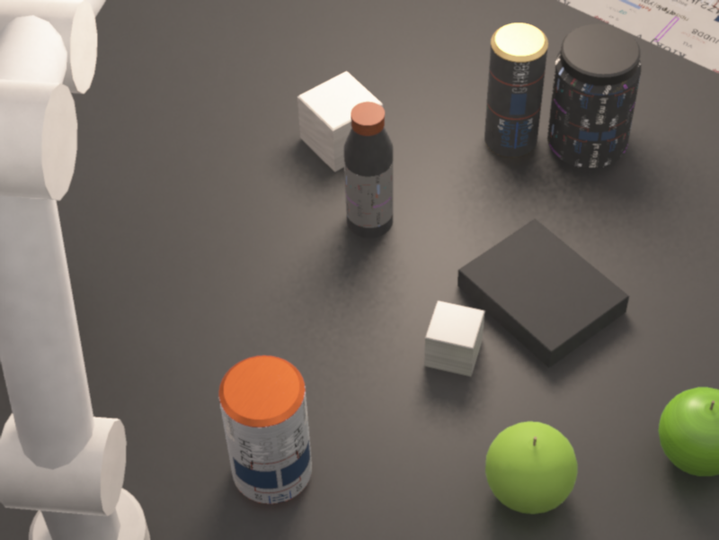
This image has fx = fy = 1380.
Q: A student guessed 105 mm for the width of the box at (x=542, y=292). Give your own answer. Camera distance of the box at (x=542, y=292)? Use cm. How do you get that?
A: True size: about 12.4 cm
Opposite edges: (493, 246), (592, 335)
Apparent size = sqrt((592 - 493)^2 + (335 - 246)^2) = 133 px
Distance = focal length * true size / apparent size = 1380 * 12.4 / 133 = 128.7 cm
